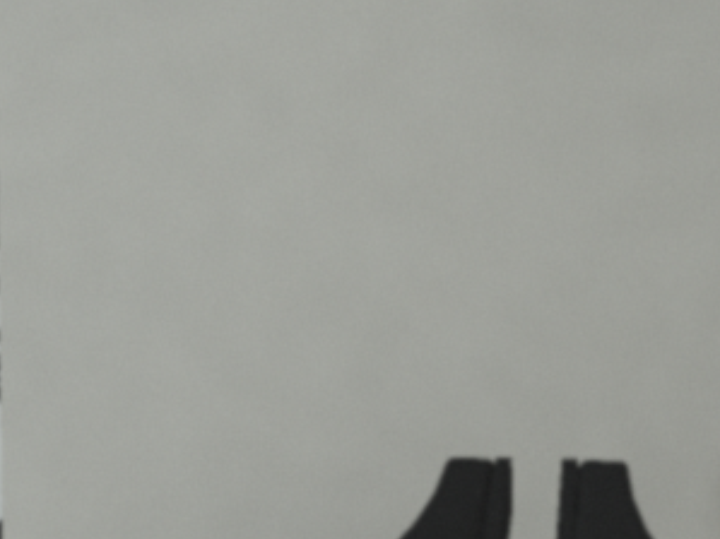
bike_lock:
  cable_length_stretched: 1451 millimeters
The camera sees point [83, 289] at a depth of 239 millimeters.
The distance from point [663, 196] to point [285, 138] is 69 millimeters.
